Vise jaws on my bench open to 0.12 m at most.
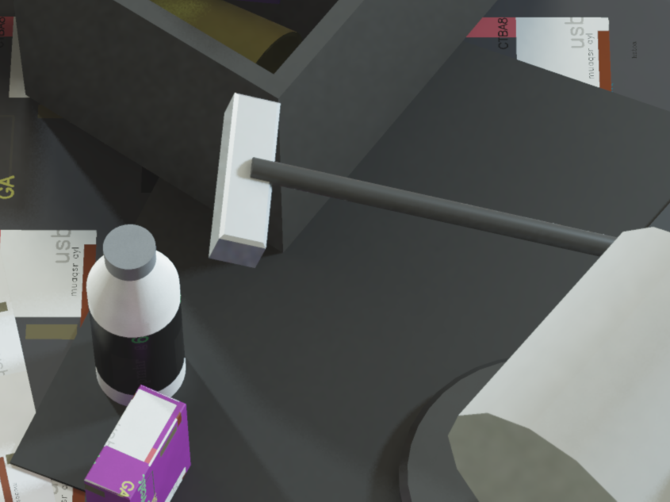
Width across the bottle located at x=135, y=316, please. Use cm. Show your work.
Distance from the camera ≈ 228.3 cm
Edges: (90, 319), (181, 309)
Size in pixels = √((181 - 90)² + (319 - 309)²) = 92 px
Focal length ≈ 3940 px
True size = distance from the camera × size in pixels / focal length = 228.3 × 92 / 3940 = 5.3 cm
